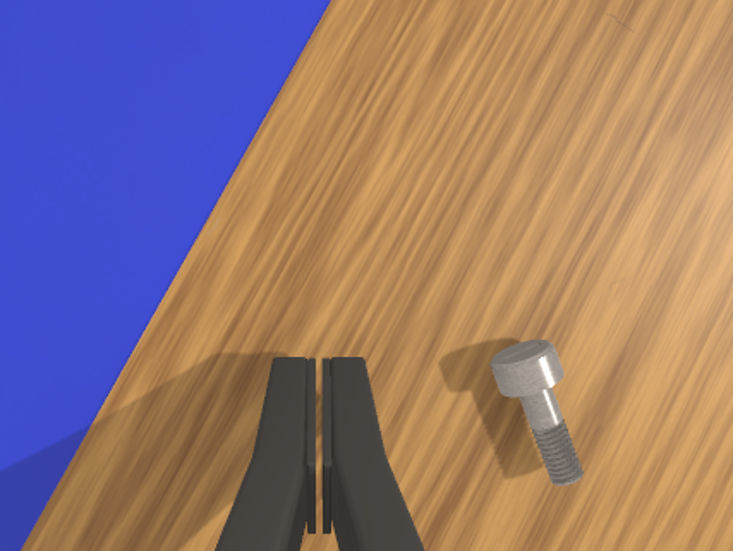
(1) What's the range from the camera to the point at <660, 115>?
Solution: 15.4 cm
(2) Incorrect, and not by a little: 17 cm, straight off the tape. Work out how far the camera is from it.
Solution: 17 cm
